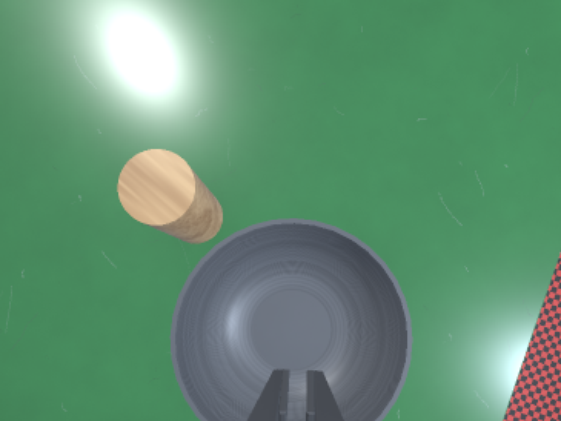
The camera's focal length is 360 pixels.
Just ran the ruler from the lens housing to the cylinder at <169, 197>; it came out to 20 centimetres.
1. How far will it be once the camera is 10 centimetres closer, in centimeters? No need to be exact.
10
